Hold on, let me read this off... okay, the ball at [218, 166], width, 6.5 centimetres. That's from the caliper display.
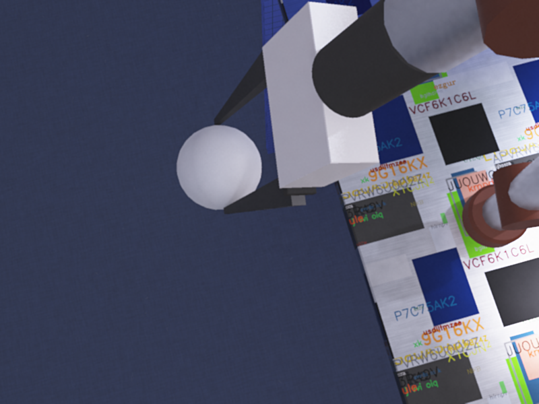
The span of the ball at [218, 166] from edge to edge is 6.5 centimetres.
